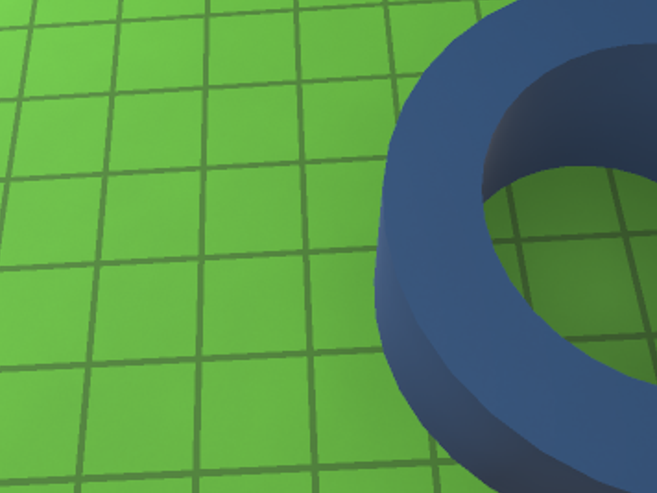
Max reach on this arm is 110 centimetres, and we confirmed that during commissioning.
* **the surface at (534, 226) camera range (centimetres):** 19
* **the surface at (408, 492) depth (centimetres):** 16
